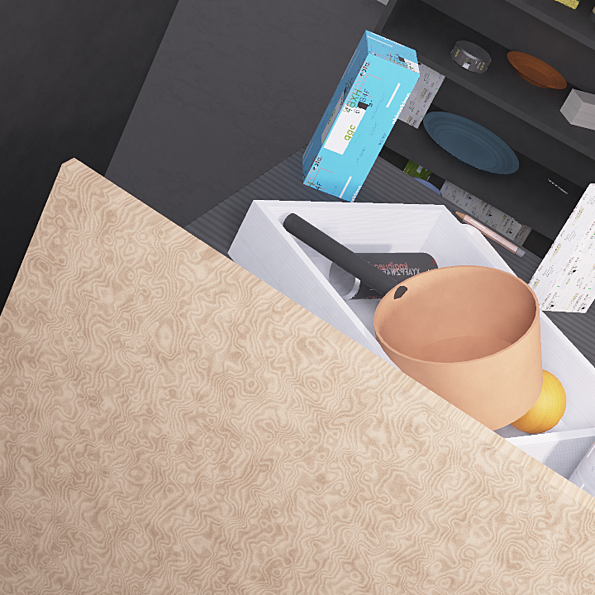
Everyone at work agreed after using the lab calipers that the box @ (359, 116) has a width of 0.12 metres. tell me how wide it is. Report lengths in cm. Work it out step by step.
Real size ≈ 12.0 cm (as stated)
There's nothing to calculate: the width is 12.0 cm.
